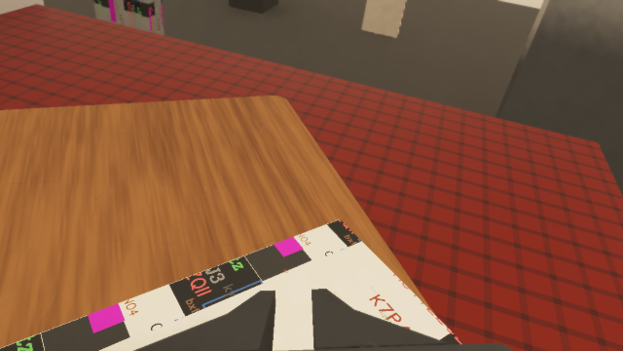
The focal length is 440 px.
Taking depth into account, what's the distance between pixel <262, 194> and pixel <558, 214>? Straight-line distance, pixel <262, 194> to pixel <558, 214>: 25.4 cm.
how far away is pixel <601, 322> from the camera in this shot Seen from the camera, pixel <601, 322> lies at a depth of 29.1 cm.
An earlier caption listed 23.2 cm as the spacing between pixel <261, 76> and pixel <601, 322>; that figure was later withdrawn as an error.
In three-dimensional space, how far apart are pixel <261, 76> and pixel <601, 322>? From pixel <261, 76> to pixel <601, 322> it is 40.9 cm.
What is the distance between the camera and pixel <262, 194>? Pixel <262, 194> is at a depth of 35.2 cm.
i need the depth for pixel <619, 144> The distance from the camera to pixel <619, 144> is 127.3 cm.
